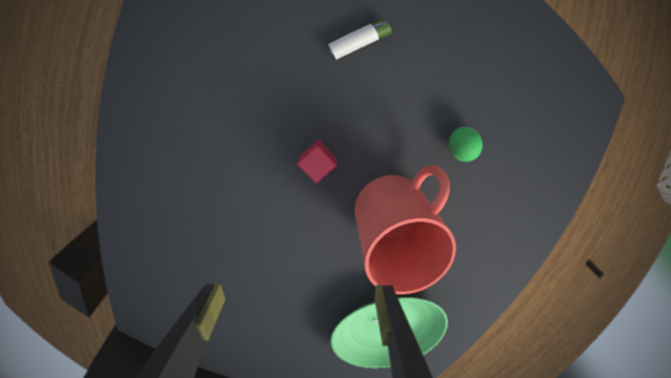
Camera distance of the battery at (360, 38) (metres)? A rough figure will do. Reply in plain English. The depth at the battery at (360, 38) is 0.25 metres.
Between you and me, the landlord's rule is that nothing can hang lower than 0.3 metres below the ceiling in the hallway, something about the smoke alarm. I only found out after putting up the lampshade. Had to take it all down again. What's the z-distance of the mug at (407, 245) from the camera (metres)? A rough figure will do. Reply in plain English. The distance from the camera to the mug at (407, 245) is 0.33 metres.
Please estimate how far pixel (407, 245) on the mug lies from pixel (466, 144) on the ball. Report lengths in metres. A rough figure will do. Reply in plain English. From pixel (407, 245) on the mug to pixel (466, 144) on the ball it is 0.14 metres.
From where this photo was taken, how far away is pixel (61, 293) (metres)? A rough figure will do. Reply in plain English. In camera coordinates, pixel (61, 293) has a depth of 0.93 metres.
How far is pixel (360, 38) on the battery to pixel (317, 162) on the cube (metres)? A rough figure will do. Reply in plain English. From pixel (360, 38) on the battery to pixel (317, 162) on the cube it is 0.13 metres.
